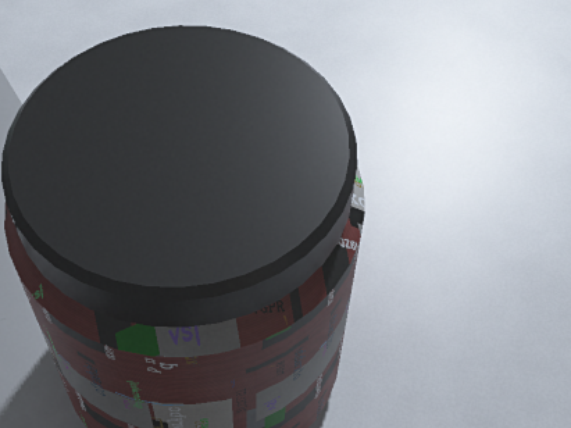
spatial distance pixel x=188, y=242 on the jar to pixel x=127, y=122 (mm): 36
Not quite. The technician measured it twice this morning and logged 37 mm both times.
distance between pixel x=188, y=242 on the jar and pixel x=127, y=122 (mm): 37
